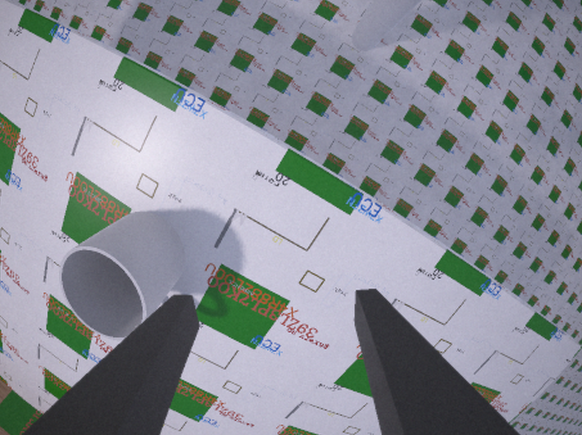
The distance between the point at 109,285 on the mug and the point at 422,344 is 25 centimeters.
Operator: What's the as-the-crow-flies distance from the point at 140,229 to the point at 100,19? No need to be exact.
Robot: 101 centimeters
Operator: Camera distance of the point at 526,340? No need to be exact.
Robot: 27 centimeters
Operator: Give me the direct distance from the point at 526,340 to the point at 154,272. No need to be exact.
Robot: 38 centimeters
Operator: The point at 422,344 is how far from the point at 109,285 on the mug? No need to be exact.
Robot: 25 centimeters
